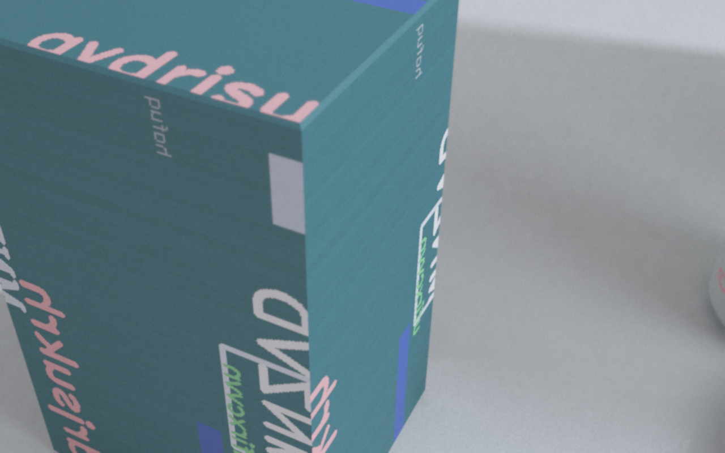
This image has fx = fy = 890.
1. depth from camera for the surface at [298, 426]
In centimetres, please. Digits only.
17.7
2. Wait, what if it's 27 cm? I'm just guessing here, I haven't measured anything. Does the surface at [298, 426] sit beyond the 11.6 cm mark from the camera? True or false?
True
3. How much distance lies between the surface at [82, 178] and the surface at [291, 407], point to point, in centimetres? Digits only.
5.9
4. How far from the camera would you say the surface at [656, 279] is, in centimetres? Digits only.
29.4
